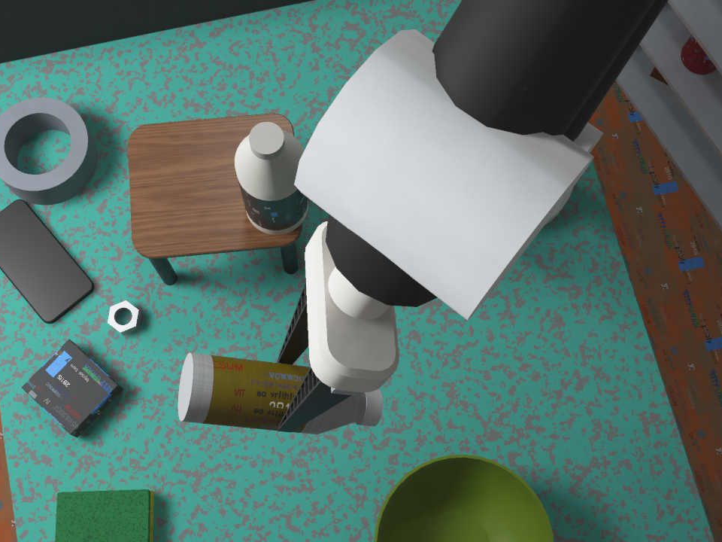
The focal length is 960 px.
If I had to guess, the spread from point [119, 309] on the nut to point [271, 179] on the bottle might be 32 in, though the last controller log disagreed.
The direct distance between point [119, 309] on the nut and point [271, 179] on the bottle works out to 12.6 in.
